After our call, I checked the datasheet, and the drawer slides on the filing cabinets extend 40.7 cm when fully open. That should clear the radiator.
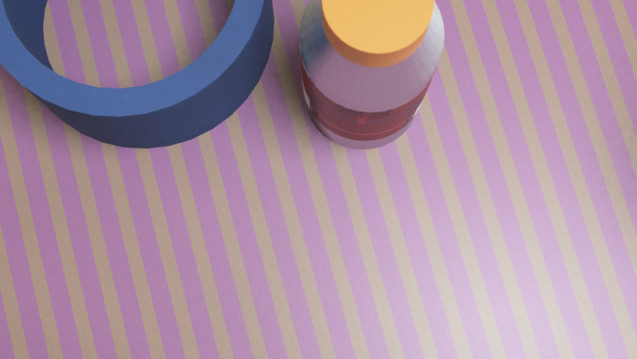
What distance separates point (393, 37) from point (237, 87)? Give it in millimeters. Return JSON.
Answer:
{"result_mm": 85}
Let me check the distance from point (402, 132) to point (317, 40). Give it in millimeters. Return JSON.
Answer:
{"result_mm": 78}
